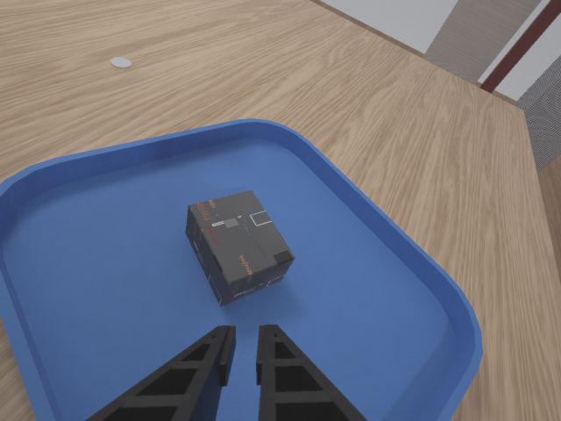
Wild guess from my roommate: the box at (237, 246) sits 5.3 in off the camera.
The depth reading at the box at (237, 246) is 7.7 in.
